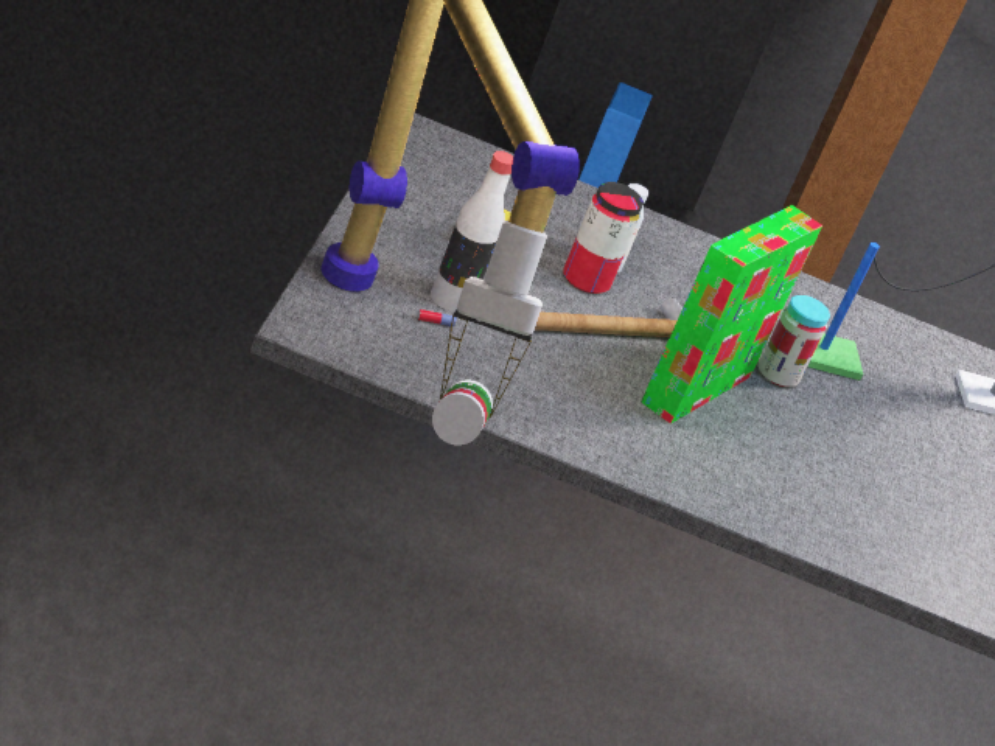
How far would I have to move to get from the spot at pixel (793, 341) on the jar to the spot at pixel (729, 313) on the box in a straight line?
0.22 m or so.
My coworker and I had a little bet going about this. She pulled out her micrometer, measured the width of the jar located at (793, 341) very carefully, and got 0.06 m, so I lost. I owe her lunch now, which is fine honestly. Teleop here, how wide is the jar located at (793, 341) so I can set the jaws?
0.06 m, going by the figure you gave.
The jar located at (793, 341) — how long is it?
0.13 m end to end.
